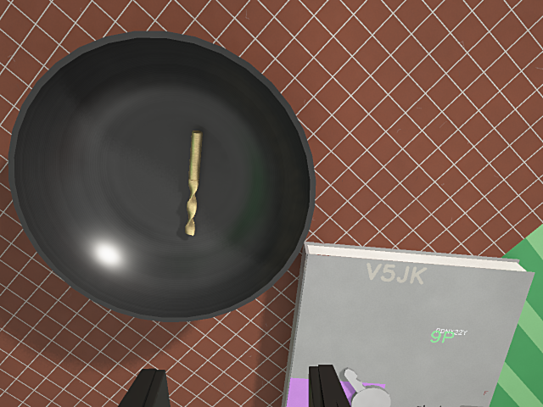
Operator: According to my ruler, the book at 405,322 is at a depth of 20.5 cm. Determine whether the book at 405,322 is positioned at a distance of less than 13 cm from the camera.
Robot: nope
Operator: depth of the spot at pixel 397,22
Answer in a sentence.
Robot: The scene depth at the spot at pixel 397,22 is 17.3 cm.
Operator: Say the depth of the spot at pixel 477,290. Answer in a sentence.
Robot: Along the camera's viewing axis, the spot at pixel 477,290 is 20 cm out.
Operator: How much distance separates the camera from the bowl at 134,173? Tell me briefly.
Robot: The depth of the bowl at 134,173 is 18.9 cm.
